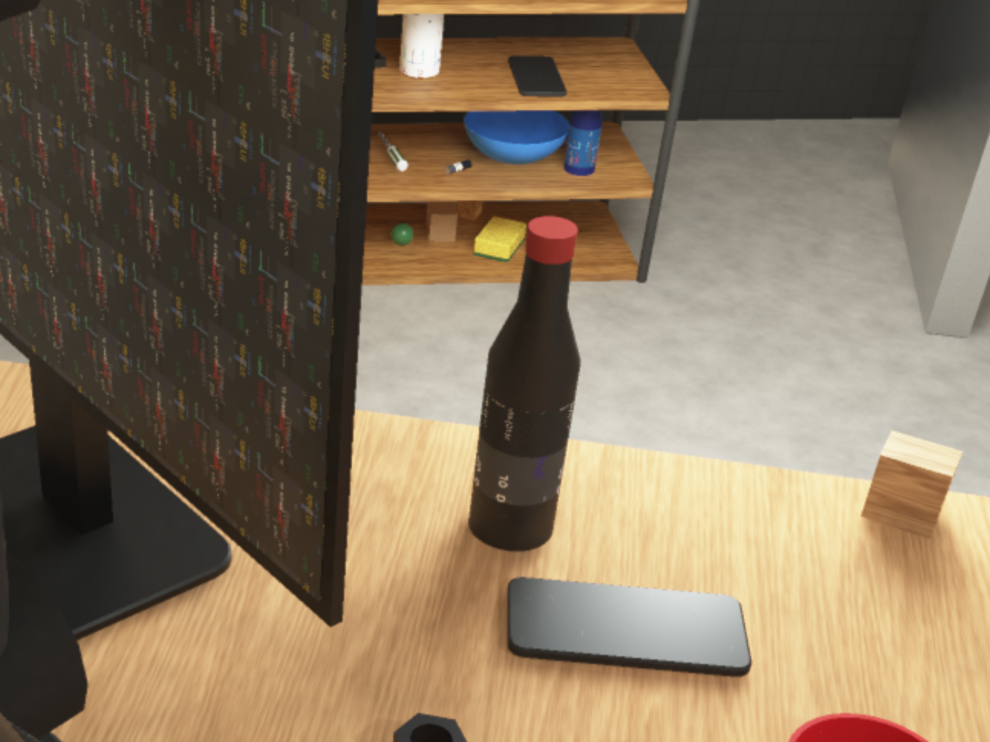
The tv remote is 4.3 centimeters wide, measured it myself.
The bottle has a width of 5.9 centimeters.
